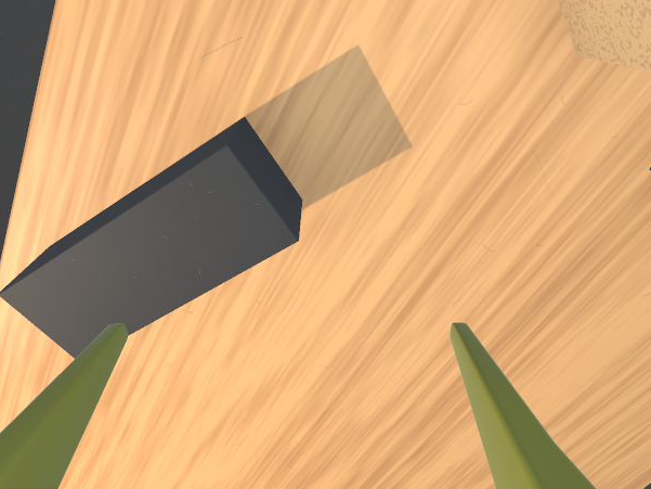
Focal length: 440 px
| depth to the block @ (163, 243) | 0.23 m |
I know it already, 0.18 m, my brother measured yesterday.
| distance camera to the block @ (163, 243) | 0.18 m |
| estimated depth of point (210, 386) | 0.28 m |
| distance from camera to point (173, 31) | 0.18 m |
